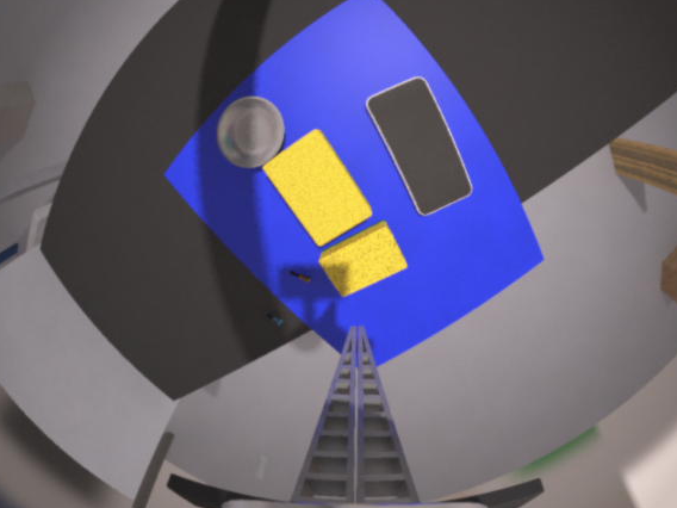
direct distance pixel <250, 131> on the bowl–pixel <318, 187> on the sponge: 0.108 m
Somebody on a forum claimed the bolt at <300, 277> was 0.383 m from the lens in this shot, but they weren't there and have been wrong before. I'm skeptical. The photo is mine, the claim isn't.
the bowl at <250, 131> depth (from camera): 0.295 m
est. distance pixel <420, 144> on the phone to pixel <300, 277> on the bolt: 0.22 m
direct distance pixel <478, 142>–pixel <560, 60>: 0.185 m
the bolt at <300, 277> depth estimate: 0.365 m
